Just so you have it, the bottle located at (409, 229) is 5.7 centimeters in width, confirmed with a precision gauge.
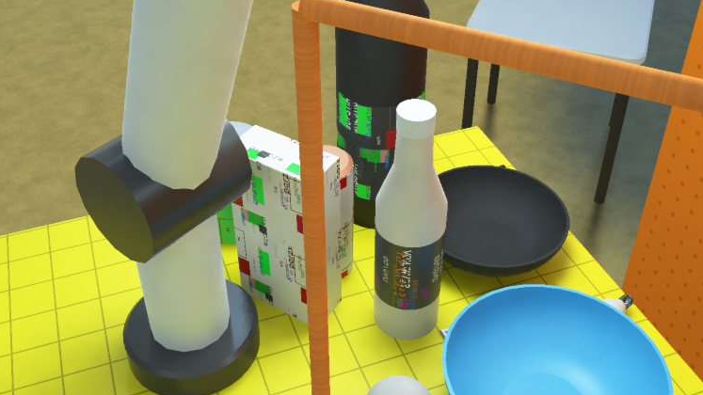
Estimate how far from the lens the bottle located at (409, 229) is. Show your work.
Real size ≈ 5.7 cm (given)
Edge pixels: (376, 218), (445, 221)
Apparent size = √((445 - 376)² + (221 - 218)²) = 69 px
Focal length ≈ 800 px
Depth = focal length · real size / apparent size = 800 · 5.7 / 69 = 66.1 cm
